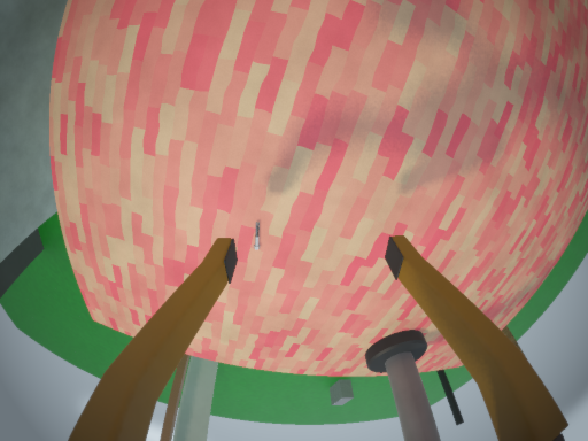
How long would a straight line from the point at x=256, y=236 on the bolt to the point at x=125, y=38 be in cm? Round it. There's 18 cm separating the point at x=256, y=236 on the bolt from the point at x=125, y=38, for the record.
18 cm
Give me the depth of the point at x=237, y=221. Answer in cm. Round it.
18 cm
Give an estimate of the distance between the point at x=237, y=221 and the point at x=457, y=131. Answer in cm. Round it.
18 cm
